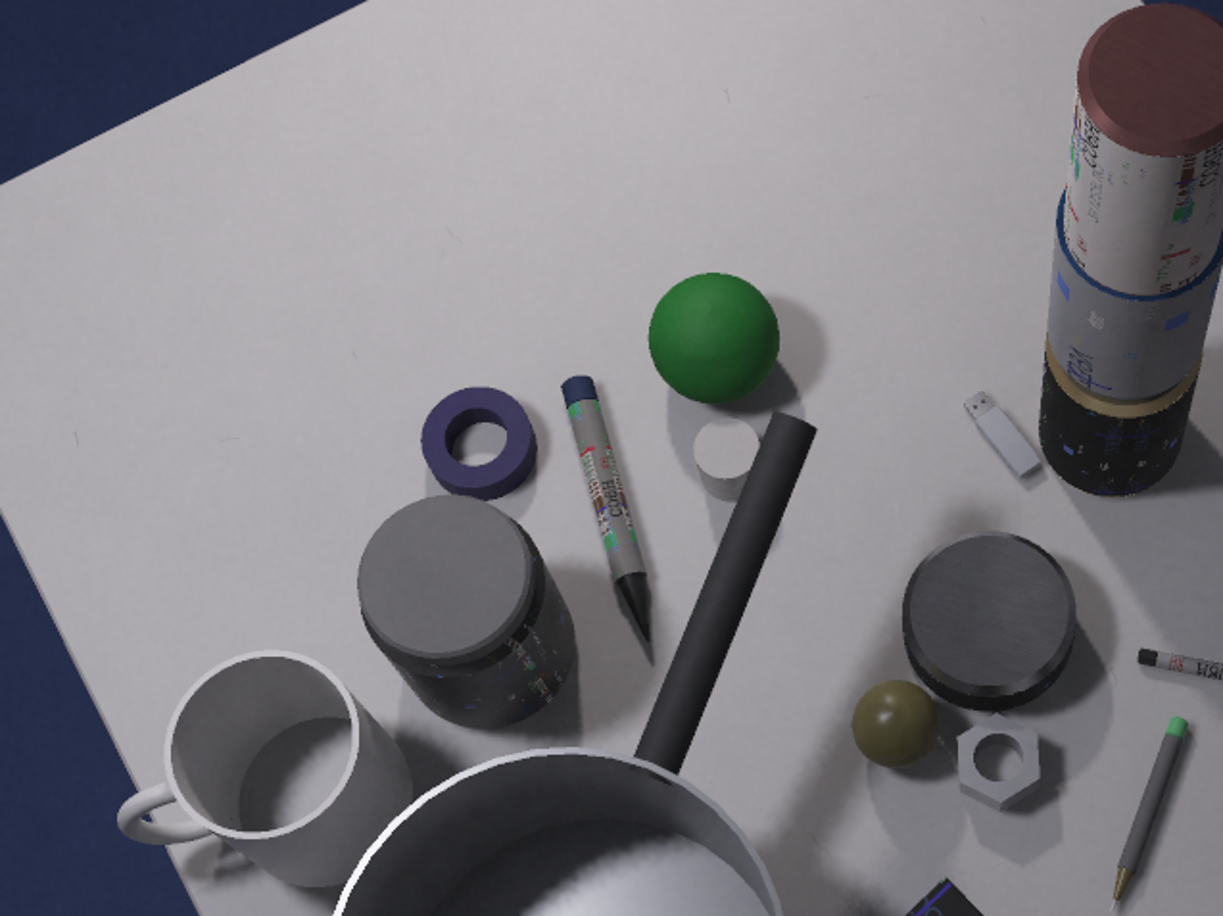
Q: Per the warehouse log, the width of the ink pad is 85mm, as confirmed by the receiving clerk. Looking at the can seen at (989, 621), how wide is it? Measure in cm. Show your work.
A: Depth ≈ 108.3 cm
Edge pixels: (903, 621), (1076, 621)
Span in pixels = 1076 − 903 = 173 px
Focal length ≈ 2240 px
Physical span = depth × span in pixels ÷ focal length = 108.3 × 173 ÷ 2240 = 8.4 cm
